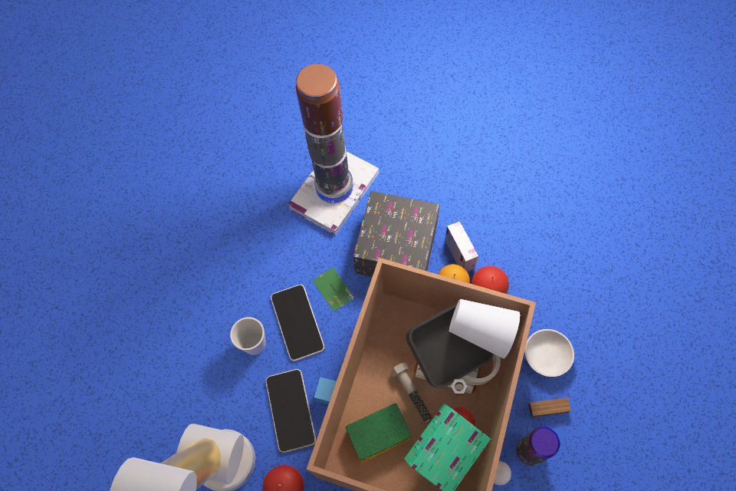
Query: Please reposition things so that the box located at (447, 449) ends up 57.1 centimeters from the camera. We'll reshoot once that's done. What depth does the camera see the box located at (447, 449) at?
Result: roughly 115.6 centimeters
